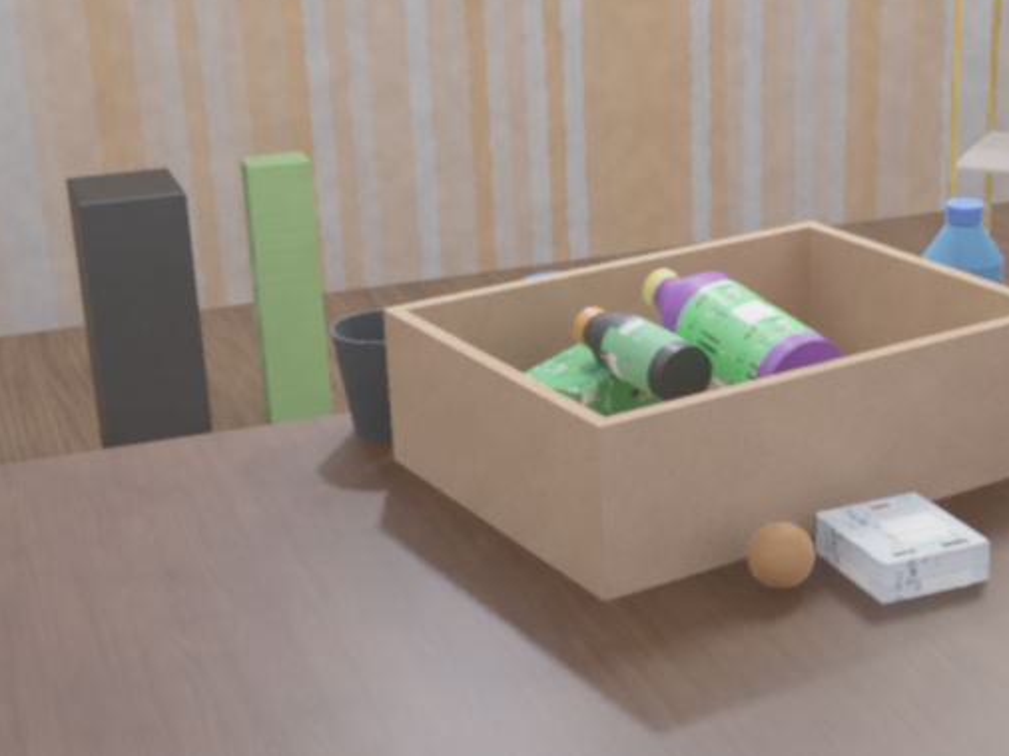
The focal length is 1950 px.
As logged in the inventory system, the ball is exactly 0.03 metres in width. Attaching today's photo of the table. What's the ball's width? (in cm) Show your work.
Physical size = 3.0 cm, as given
So the width is 3.0 cm.
